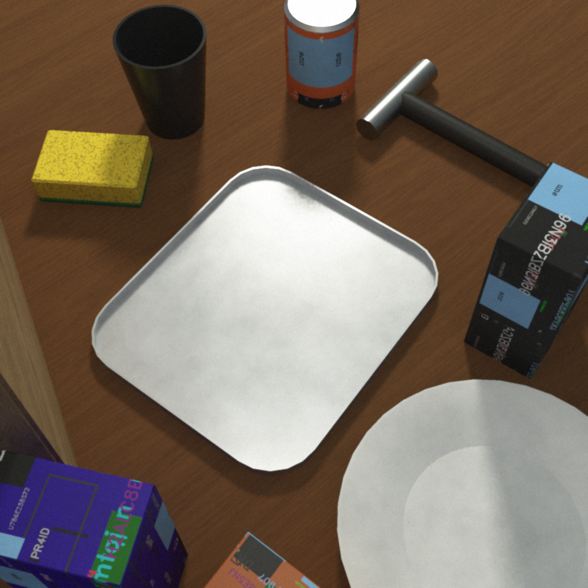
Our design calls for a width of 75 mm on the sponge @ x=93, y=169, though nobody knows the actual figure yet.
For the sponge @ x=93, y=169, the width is 72 mm.
